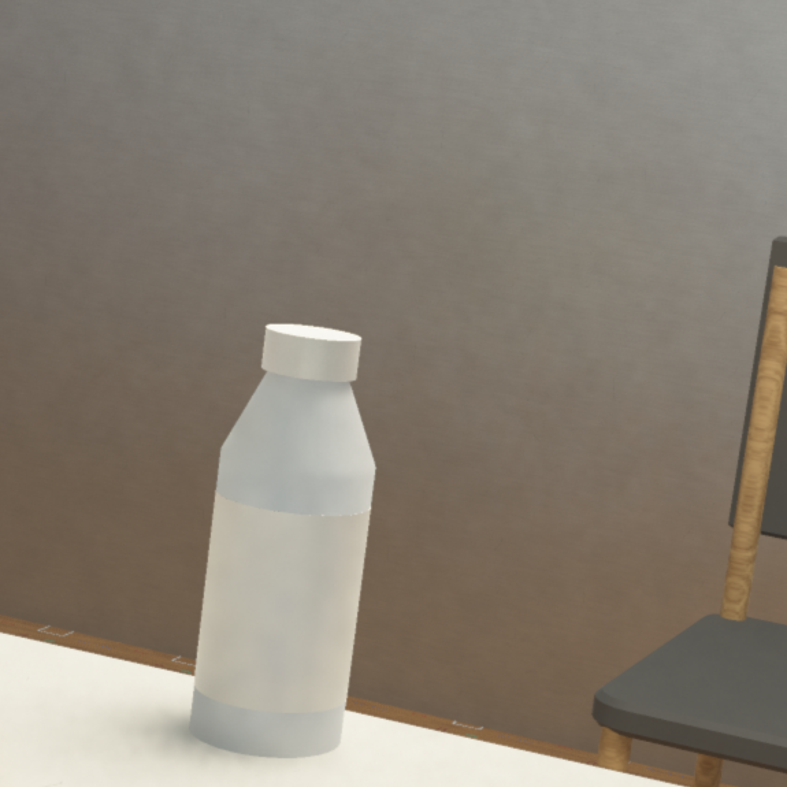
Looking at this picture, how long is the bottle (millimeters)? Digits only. 137
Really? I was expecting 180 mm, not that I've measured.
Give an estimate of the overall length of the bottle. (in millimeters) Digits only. 137
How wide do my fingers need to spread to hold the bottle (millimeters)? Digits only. 48
